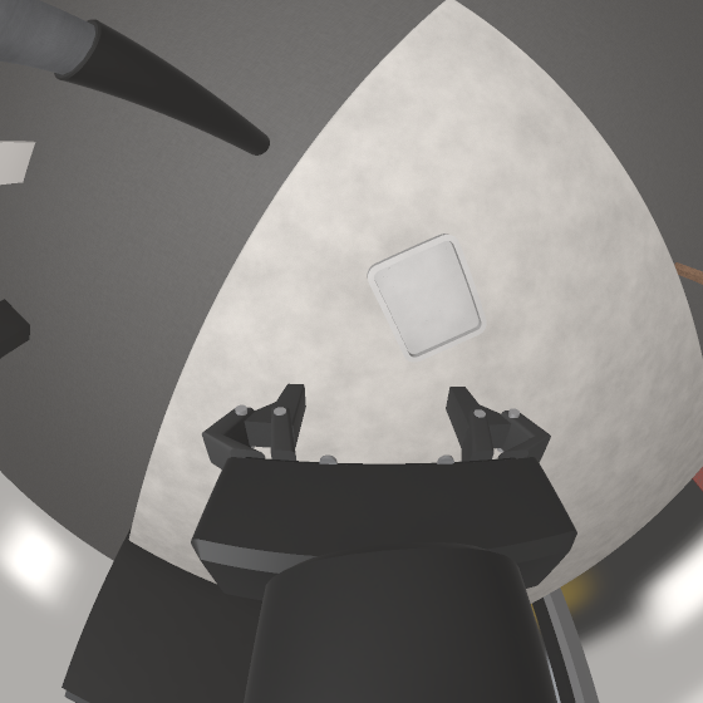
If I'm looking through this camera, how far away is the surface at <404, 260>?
293 mm

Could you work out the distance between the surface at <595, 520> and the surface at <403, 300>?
744 mm

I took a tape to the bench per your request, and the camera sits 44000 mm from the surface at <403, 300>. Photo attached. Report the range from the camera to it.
I think there's been a mix-up: it looks like 310 mm, not 44000 mm.

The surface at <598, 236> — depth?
274 mm

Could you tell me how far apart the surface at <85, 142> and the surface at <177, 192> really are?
640 mm

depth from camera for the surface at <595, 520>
530 mm

